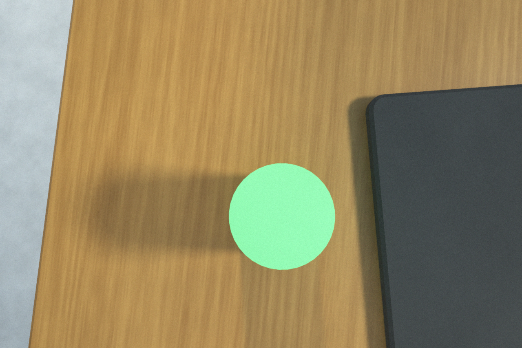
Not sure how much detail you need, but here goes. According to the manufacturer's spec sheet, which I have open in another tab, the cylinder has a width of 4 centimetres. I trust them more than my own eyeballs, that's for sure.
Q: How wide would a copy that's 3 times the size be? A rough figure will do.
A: That would be 12 centimetres.
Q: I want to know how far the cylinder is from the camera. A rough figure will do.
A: The camera sees the cylinder at a depth of 19 centimetres.
